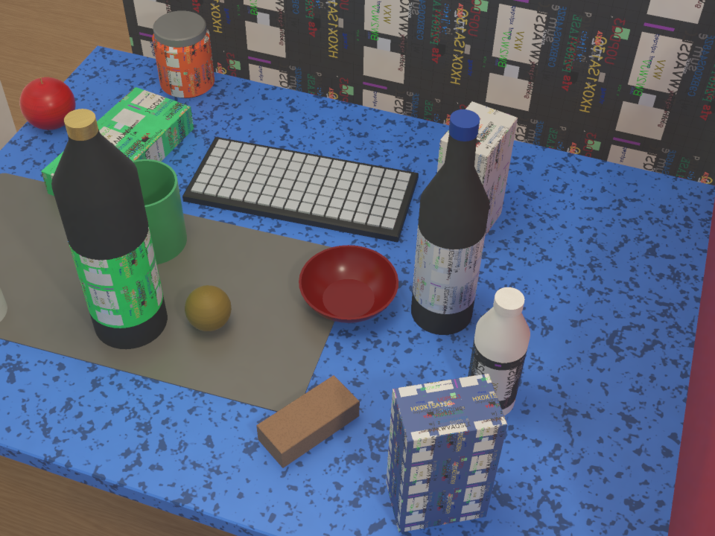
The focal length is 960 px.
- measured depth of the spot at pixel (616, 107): 1.44m.
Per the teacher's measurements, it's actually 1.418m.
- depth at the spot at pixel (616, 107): 1.418m.
